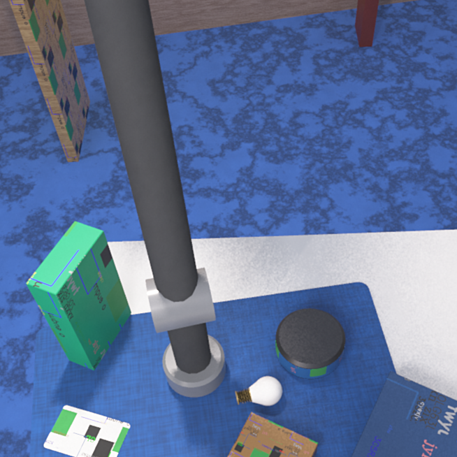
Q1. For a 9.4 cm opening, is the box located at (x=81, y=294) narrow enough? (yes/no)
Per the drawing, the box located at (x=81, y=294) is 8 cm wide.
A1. Yes

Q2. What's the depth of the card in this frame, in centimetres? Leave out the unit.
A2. 57.9

